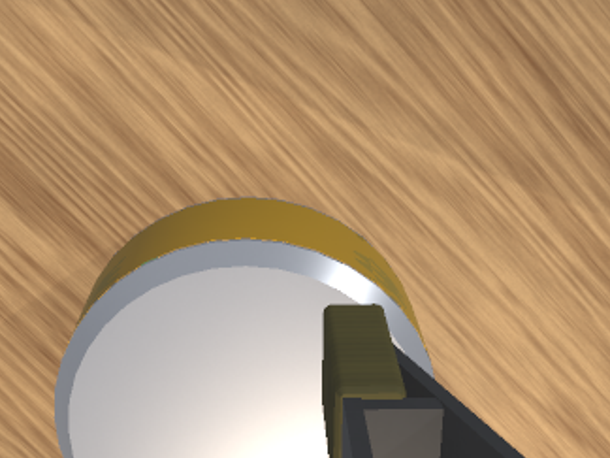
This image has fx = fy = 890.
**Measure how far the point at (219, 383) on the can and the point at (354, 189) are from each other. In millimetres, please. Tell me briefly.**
Around 57mm.

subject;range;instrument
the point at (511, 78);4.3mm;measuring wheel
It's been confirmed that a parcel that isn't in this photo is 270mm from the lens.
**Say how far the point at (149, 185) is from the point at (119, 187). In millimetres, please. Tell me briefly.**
7mm

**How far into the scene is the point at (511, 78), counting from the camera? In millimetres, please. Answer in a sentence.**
Roughly 206mm. The 4.3mm figure must have the wrong number or unit.

